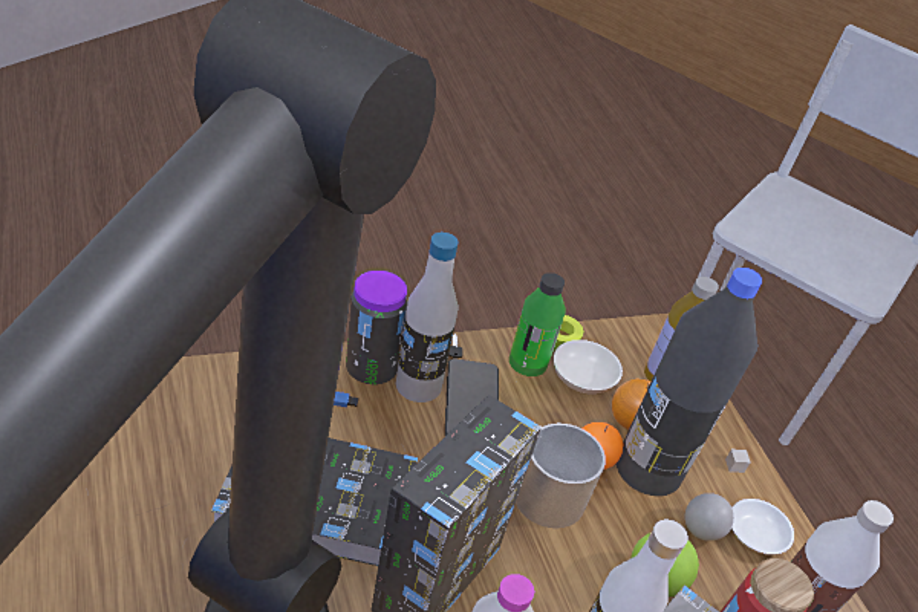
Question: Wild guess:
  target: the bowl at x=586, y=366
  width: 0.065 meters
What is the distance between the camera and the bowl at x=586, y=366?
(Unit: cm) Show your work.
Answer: Physical size ≈ 9.1 cm
Endpoints: (554, 366), (620, 366)
Size in pixels = 620 − 554 = 66 px
Focal length ≈ 870 px
Depth = focal length × physical size ÷ size in pixels = 870 × 9.1 ÷ 66 = 120.0 cm
